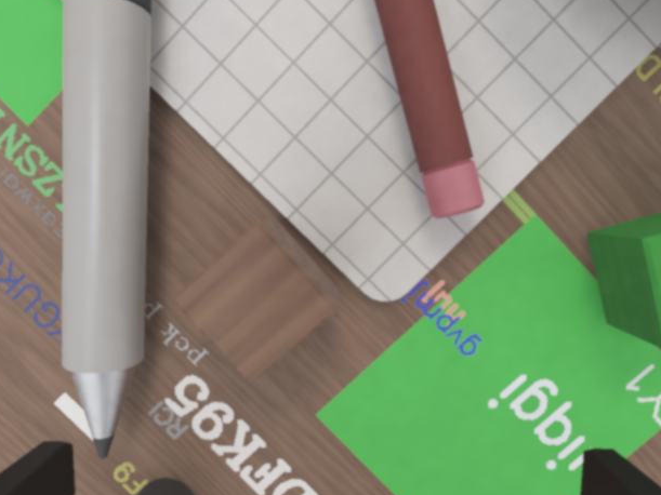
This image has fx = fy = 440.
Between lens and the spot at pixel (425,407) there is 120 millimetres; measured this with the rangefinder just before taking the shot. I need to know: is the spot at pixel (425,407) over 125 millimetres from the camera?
No
